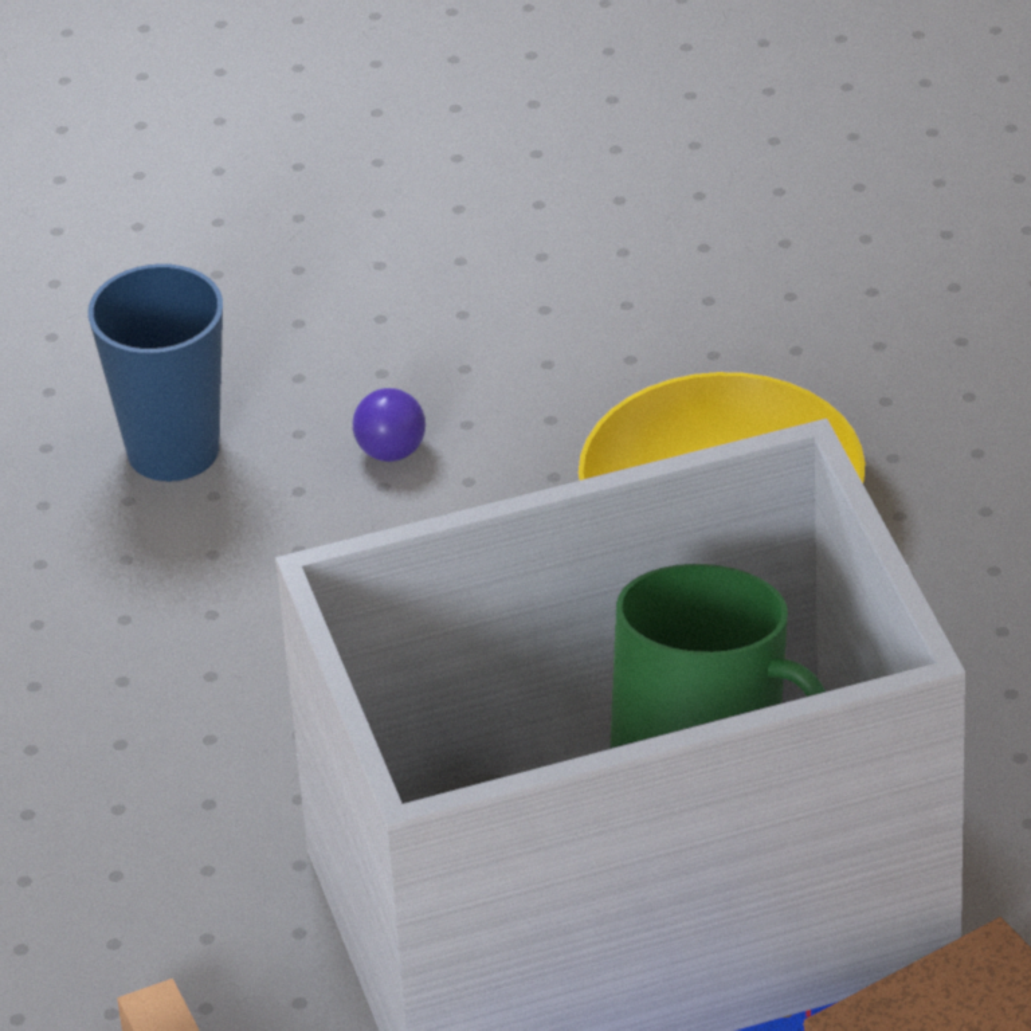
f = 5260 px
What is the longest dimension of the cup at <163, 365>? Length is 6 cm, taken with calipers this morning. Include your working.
Actual size ≈ 6.0 cm (as stated)
There's nothing to calculate: the length is 6.0 cm.
